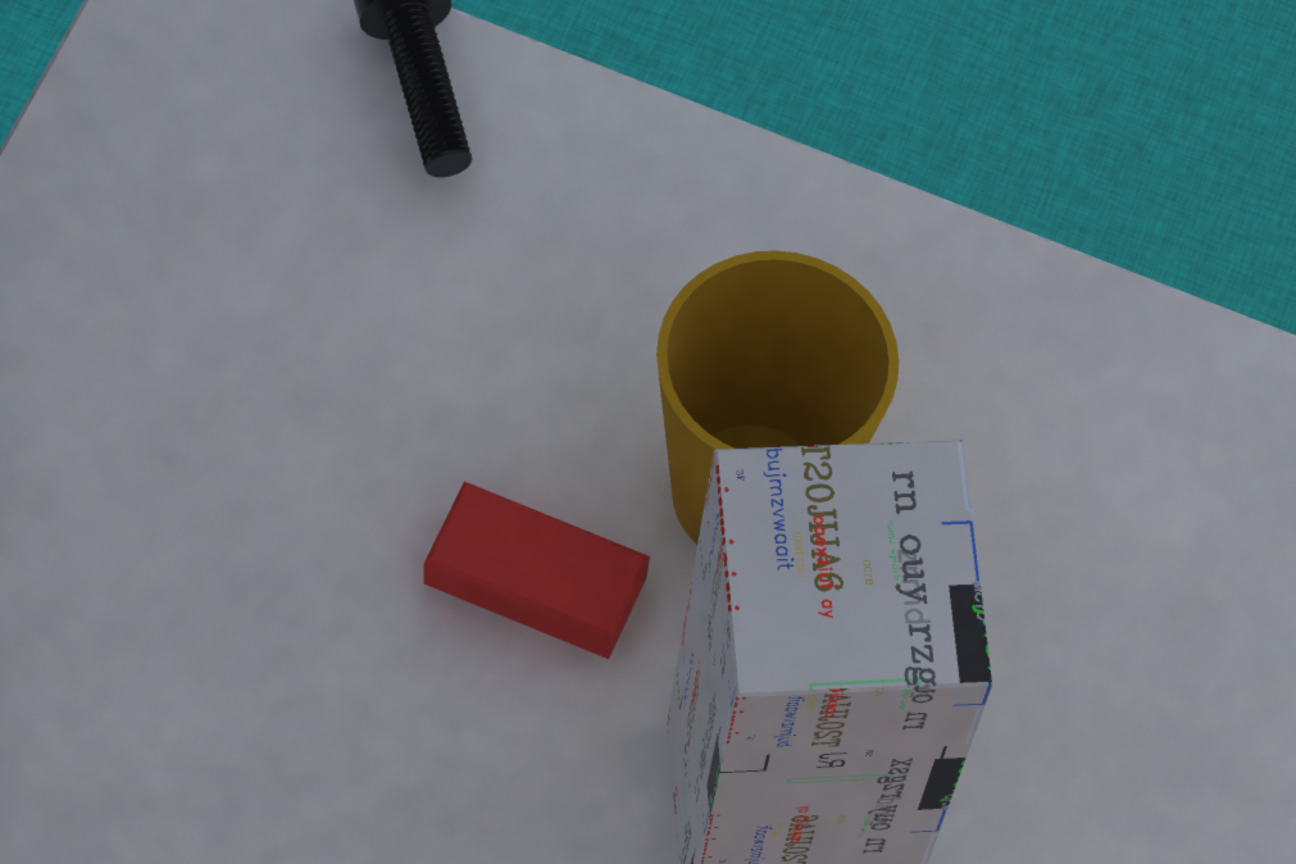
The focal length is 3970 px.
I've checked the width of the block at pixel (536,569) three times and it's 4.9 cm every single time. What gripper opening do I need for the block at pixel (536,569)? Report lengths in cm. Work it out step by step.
Actual span = 4.9 cm (from the question)
So the width is 4.9 cm.
